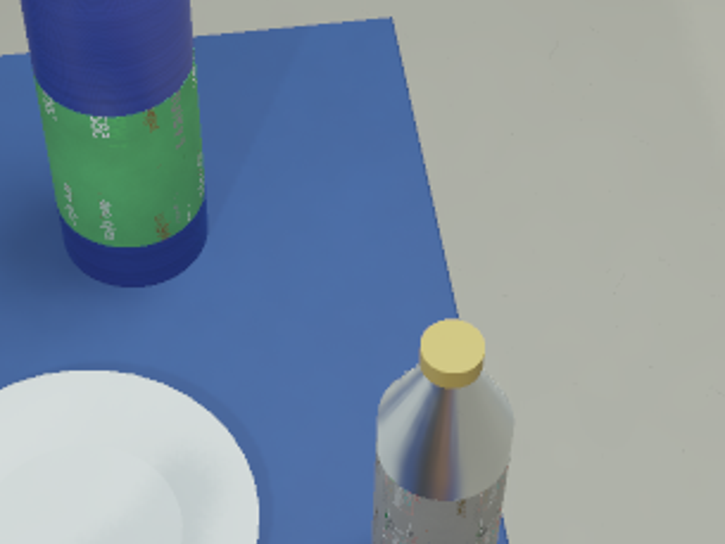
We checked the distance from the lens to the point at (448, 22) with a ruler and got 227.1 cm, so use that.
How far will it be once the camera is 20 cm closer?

207.1 cm

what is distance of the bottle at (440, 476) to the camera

94 cm

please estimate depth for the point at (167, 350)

116 cm

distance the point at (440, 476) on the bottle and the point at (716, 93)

135.7 cm

